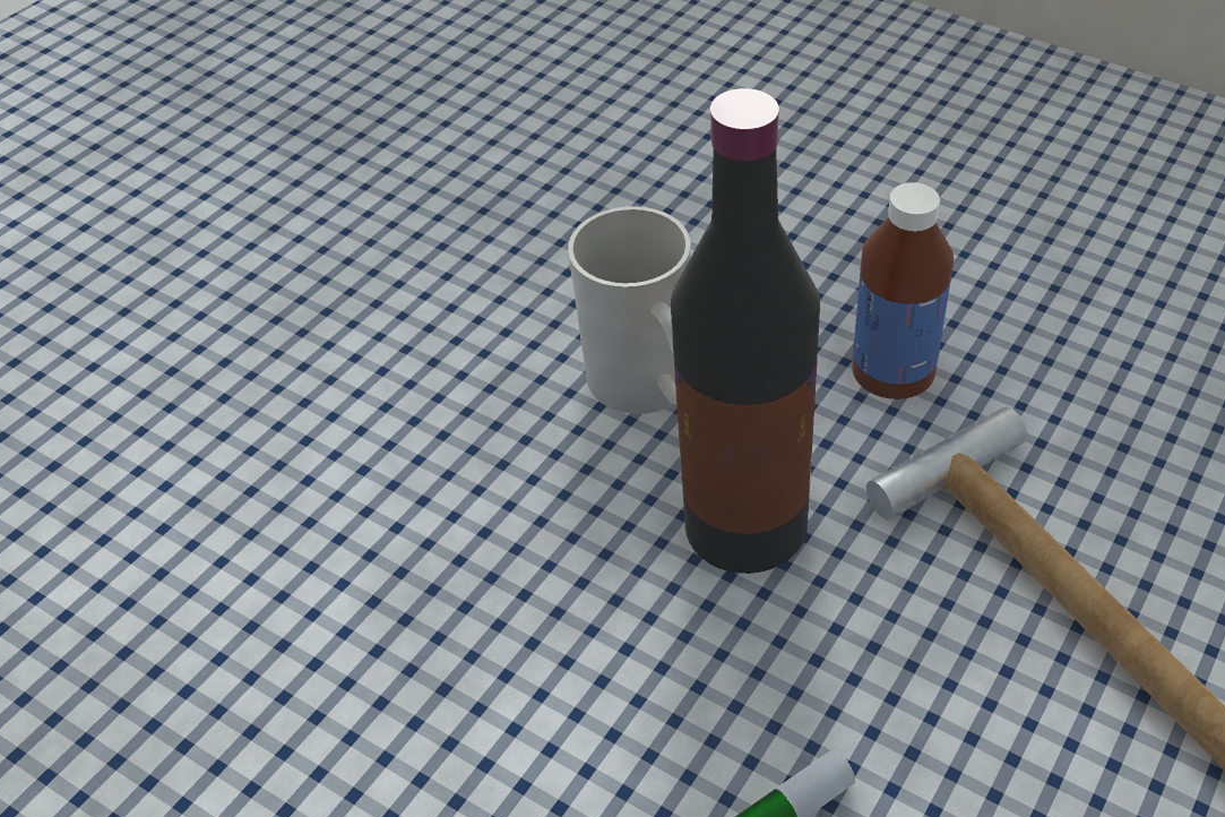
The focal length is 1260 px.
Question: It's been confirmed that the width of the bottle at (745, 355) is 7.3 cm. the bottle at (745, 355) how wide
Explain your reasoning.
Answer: Real span = 7.3 cm (your figure)
So the width is 7.3 cm.
